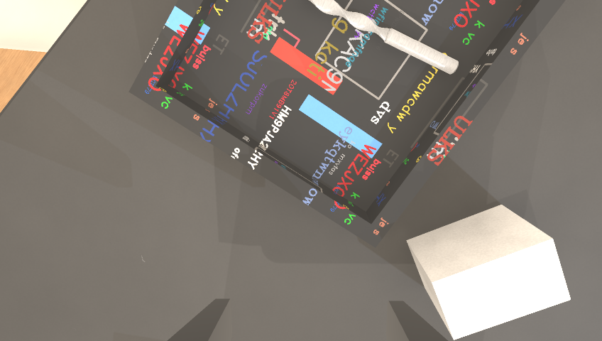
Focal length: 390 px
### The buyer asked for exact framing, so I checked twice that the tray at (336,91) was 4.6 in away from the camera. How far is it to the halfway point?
2.3 in

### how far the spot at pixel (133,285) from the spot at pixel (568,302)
approximately 6 in

